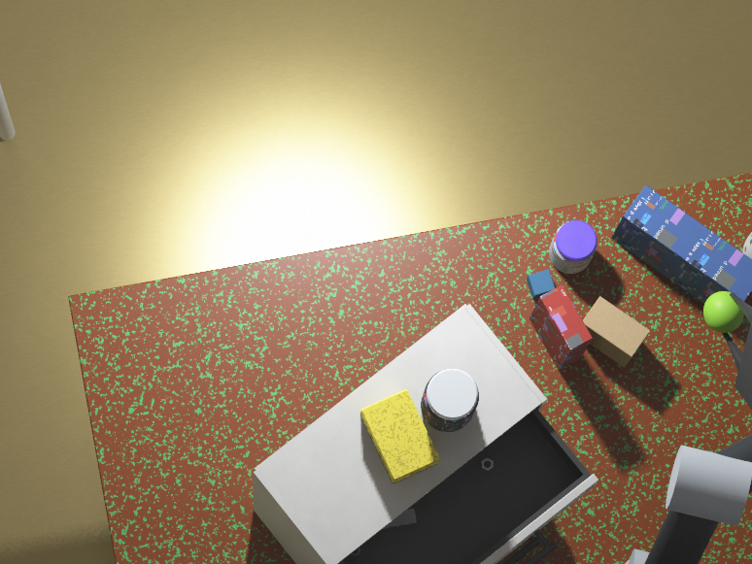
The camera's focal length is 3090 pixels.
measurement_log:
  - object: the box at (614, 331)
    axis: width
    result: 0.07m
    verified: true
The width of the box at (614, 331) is 0.07m.
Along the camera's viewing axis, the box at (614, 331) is 3.66m out.
